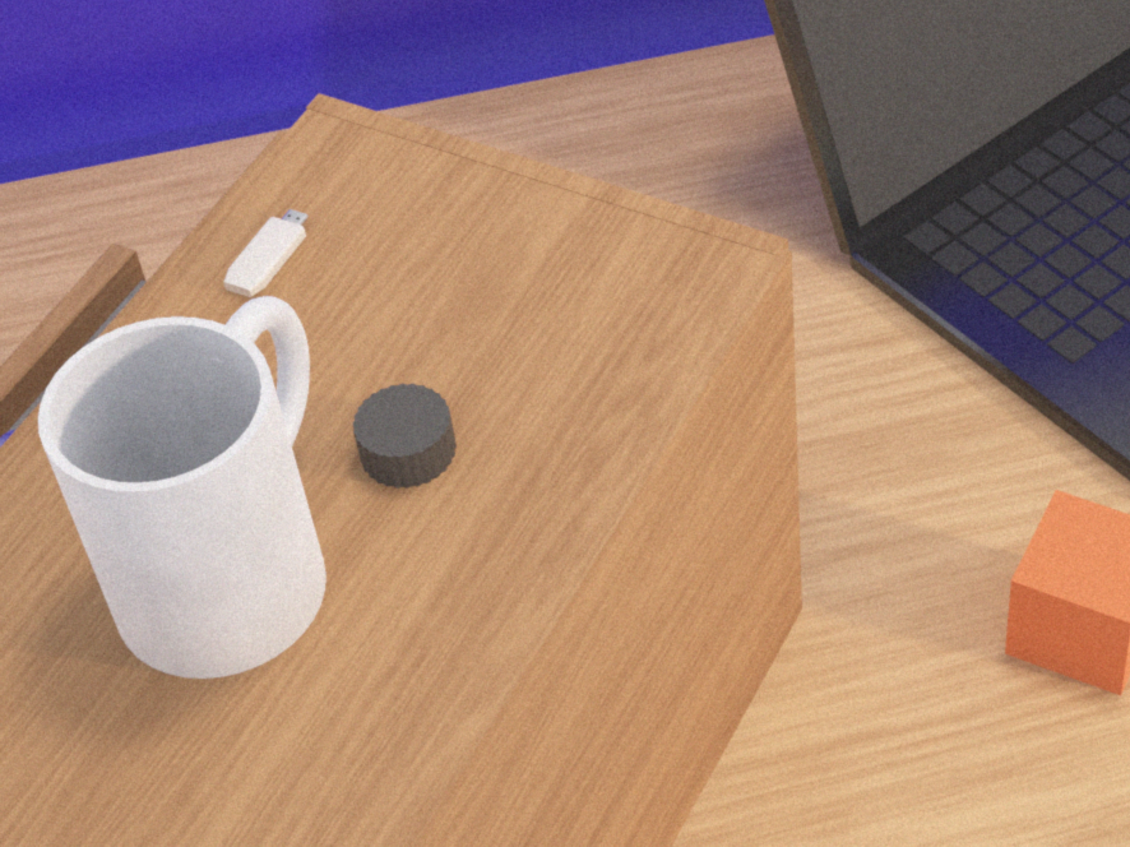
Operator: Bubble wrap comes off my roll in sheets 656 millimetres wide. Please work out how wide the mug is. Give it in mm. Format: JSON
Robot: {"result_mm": 64}
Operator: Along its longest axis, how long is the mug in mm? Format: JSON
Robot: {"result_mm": 110}
